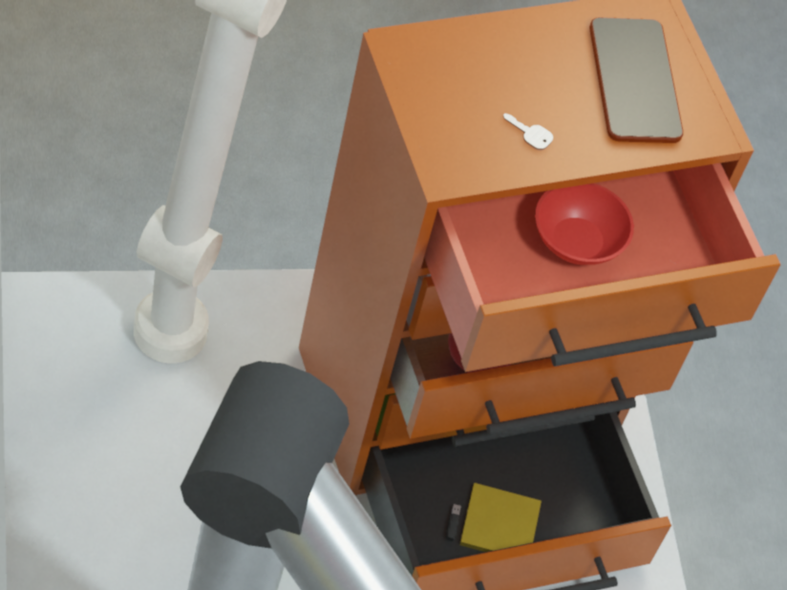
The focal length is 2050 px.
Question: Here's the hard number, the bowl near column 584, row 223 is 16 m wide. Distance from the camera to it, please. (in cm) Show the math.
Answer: 16 m can't be right, so I'll go by the picture.
Physical size ≈ 8.7 cm
Edge pixels: (539, 232), (631, 217)
Size in the image = √((631 − 539)² + (232 − 217)²) = 93 px
Distance from the camera = focal length × physical size ÷ size in the image = 2050 × 8.7 ÷ 93 = 191.8 cm
